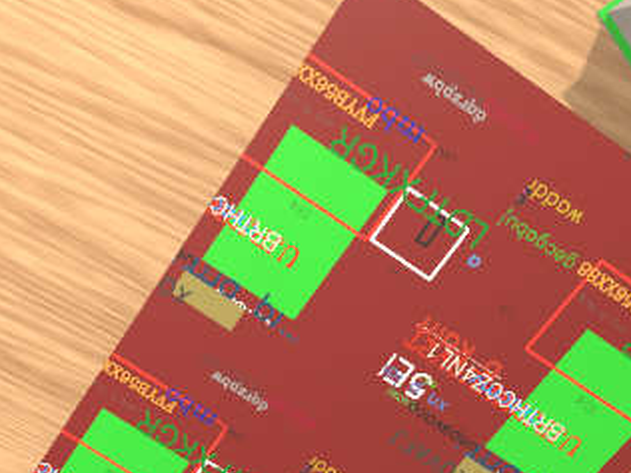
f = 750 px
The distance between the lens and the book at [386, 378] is 18.4 cm.
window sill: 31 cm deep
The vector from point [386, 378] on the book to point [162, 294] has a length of 5.8 cm.
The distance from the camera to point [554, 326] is 18.3 cm.
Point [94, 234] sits 20.4 cm from the camera.
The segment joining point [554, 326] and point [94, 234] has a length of 12.1 cm.
